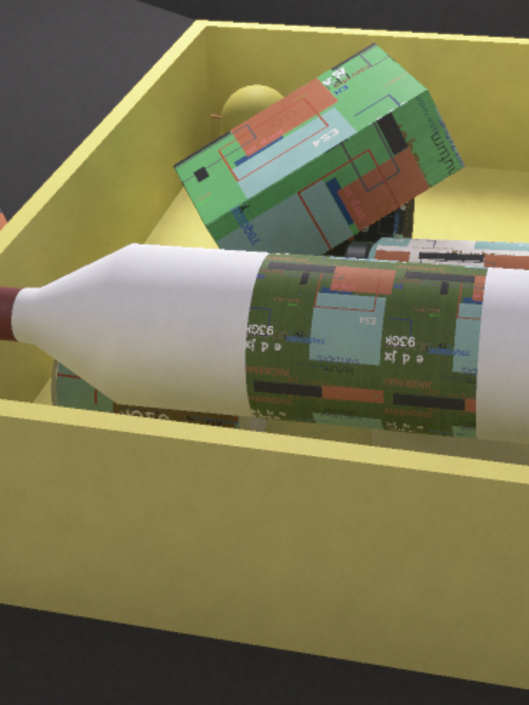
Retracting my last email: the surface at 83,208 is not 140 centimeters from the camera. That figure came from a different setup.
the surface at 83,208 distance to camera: 85 centimeters
